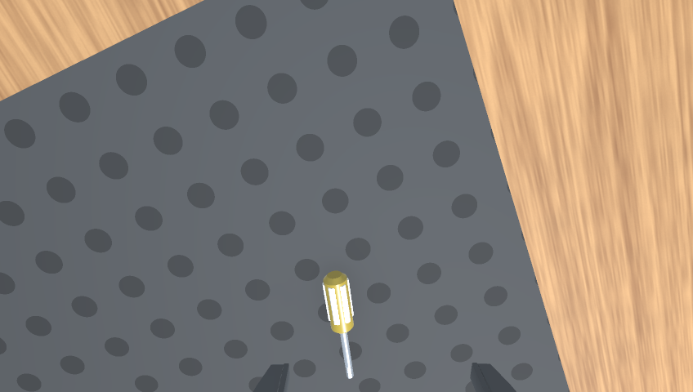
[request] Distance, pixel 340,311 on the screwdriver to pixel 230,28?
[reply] 17.8 cm
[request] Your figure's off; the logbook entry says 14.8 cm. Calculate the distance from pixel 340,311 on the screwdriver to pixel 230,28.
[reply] 14.8 cm
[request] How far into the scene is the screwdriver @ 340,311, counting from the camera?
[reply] 19.6 cm
